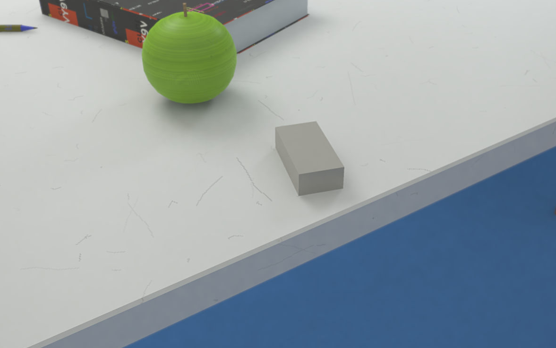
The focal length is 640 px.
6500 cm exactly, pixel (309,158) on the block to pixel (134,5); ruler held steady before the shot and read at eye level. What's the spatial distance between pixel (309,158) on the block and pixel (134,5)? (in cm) It looks closer to 28.1 cm, so I'd double-check that 6500 cm.
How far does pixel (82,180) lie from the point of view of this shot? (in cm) 43.8 cm
